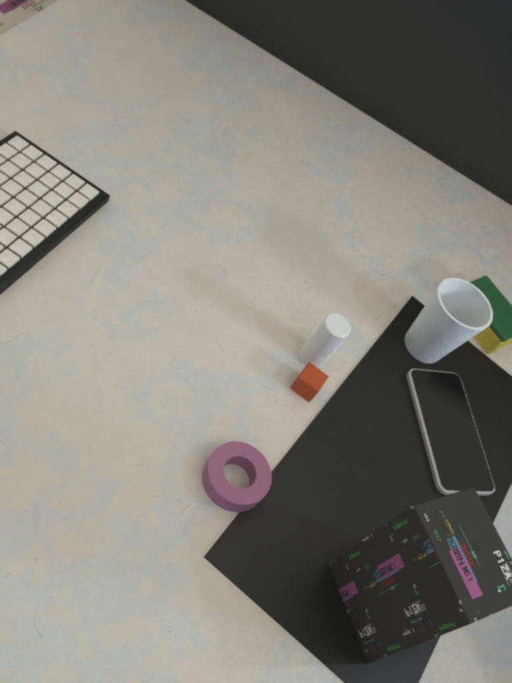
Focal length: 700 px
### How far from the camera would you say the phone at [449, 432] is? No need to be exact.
78 cm

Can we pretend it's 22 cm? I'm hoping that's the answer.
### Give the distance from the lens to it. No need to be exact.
78 cm

